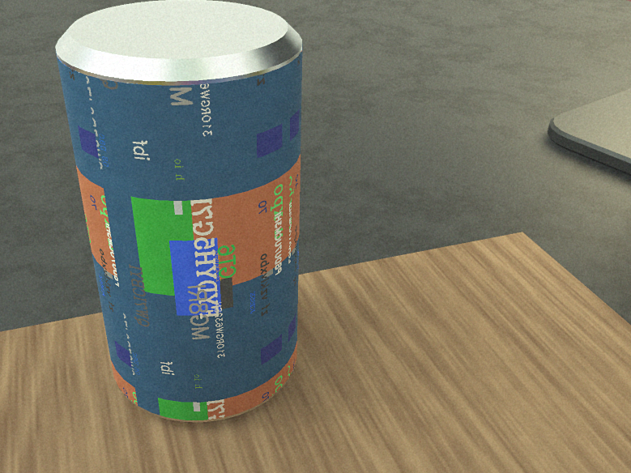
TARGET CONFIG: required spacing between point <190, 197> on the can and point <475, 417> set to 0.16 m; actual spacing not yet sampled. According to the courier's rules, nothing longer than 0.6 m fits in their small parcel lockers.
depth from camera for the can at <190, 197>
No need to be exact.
0.17 m

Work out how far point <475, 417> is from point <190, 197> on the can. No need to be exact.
0.12 m

